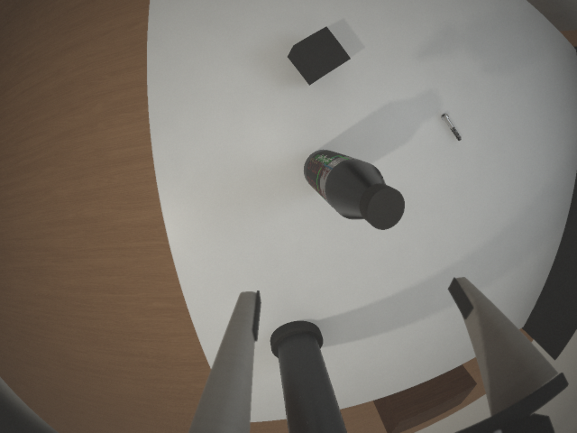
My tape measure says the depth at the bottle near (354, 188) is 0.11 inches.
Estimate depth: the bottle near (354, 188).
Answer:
About 7 inches, going by the photo. Is 0.11 inches a typo?
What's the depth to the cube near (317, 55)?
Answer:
8.6 inches
